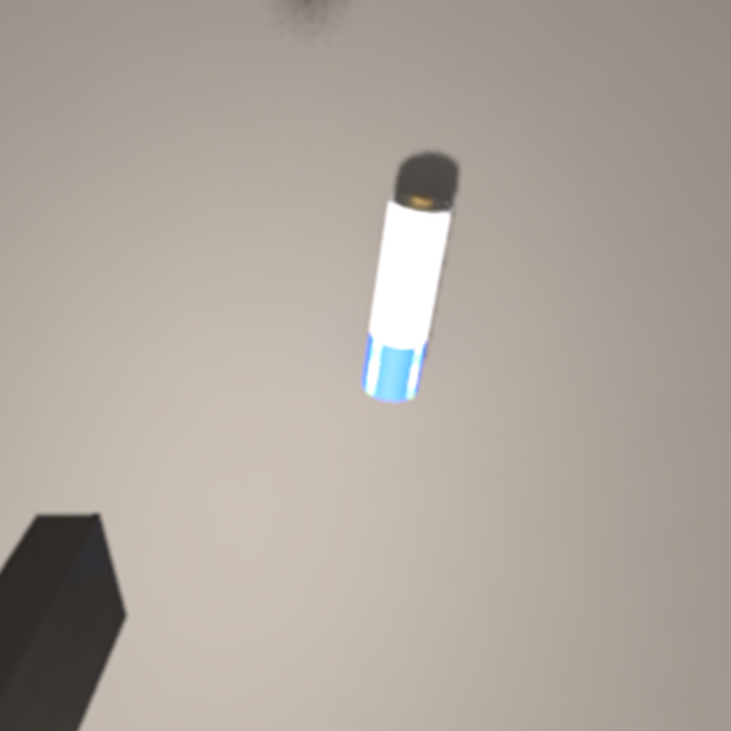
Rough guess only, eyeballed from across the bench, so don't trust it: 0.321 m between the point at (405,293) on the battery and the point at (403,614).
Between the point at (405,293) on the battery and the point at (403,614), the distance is 0.124 m.
